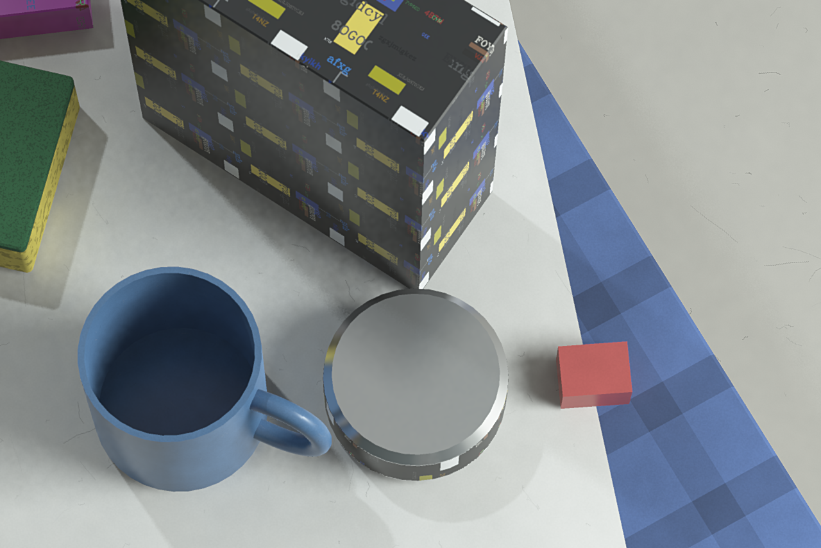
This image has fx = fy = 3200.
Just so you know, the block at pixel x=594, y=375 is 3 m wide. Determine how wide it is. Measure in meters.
I think there's been a mix-up: it looks like 0.03 m, not 3 m.

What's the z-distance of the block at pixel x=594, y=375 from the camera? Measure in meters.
1.48 m.

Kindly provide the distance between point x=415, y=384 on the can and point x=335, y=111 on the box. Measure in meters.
0.16 m.

